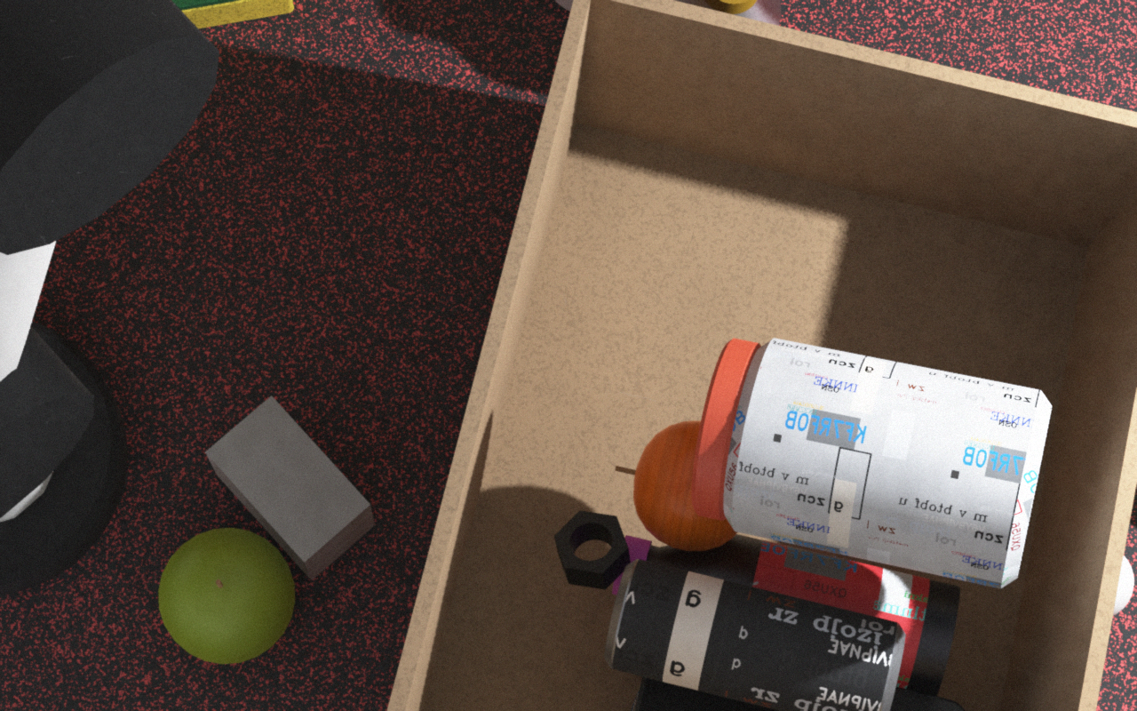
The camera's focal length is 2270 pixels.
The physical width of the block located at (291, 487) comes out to 1.8 inches.
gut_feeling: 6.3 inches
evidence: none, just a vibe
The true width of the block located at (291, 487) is 1.8 inches.
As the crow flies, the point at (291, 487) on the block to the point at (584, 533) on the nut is 5.8 inches.
